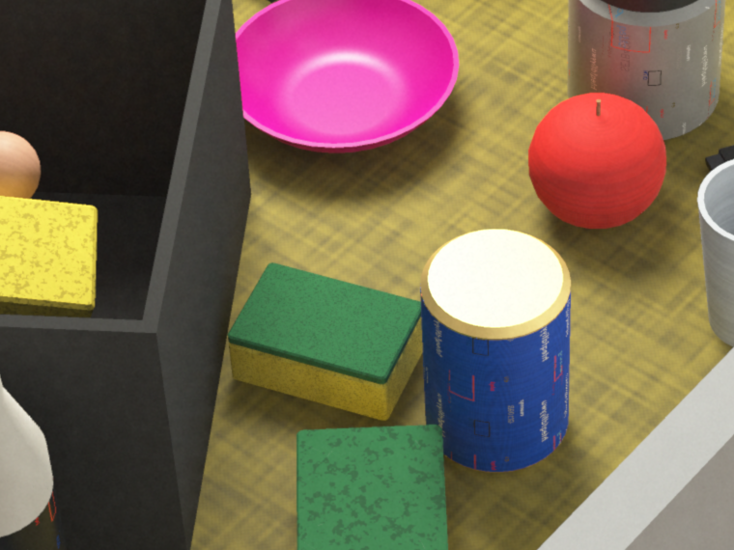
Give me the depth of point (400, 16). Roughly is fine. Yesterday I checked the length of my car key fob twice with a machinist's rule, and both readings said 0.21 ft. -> Approximately 5 ft.
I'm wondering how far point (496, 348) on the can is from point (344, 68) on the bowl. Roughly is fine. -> Approximately 1 ft.
